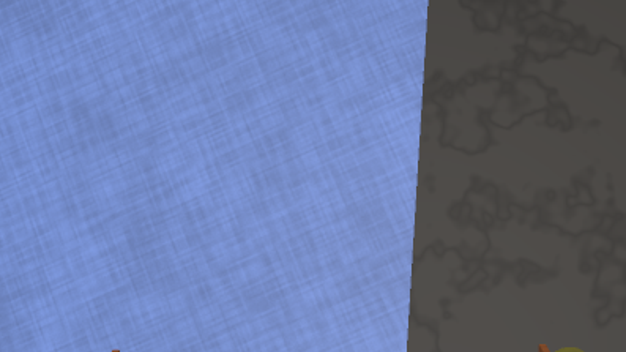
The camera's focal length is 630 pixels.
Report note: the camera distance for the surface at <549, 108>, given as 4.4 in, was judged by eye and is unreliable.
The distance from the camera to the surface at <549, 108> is 9.4 in.
